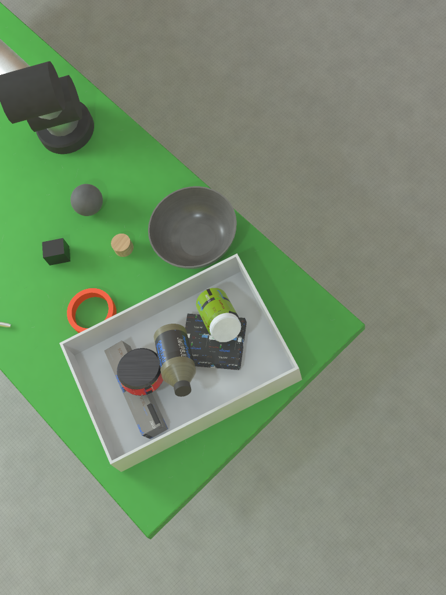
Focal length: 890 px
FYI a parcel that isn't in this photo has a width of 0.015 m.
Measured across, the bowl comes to 0.17 m.
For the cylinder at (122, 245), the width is 0.04 m.
